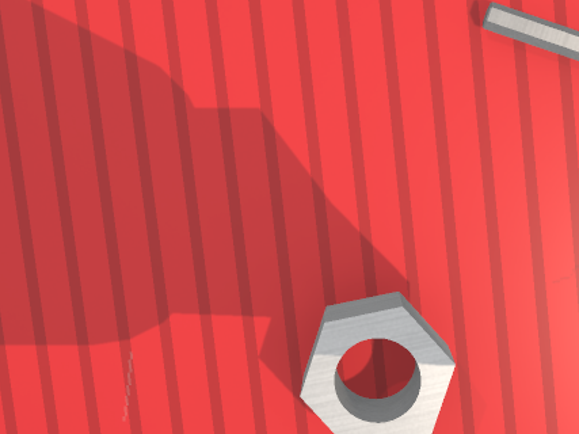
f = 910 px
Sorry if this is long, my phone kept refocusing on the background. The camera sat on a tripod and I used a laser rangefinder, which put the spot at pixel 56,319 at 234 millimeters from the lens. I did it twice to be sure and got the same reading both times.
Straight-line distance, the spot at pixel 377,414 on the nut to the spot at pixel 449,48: 90 millimeters.
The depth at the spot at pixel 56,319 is 234 millimeters.
